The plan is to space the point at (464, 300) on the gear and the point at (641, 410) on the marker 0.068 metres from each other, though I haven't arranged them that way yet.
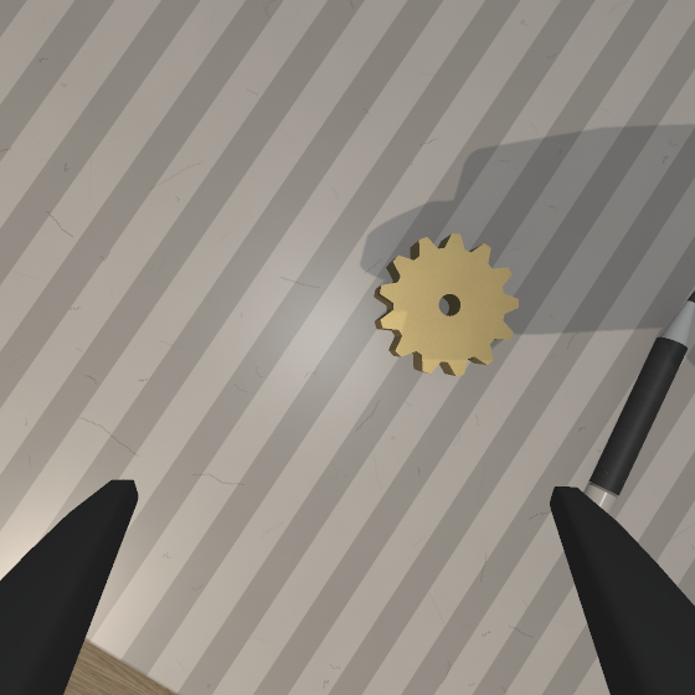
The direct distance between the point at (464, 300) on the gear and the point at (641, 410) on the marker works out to 0.082 metres.
